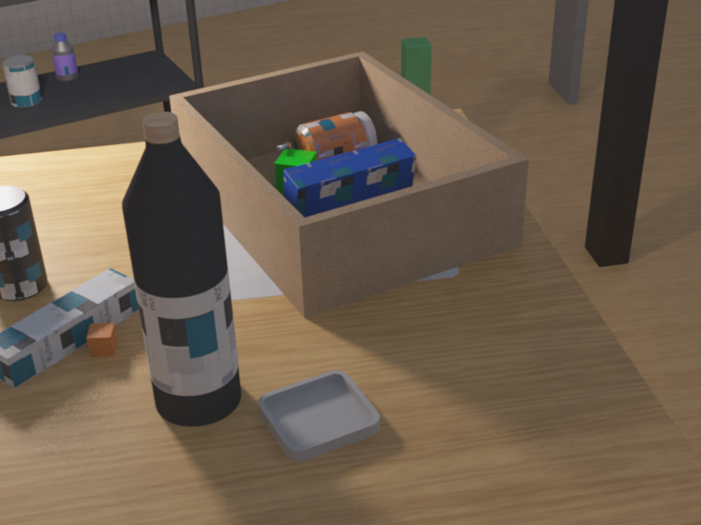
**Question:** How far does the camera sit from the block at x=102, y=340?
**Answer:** 1079 mm

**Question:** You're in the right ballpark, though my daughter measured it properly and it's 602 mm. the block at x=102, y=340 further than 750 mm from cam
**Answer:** no

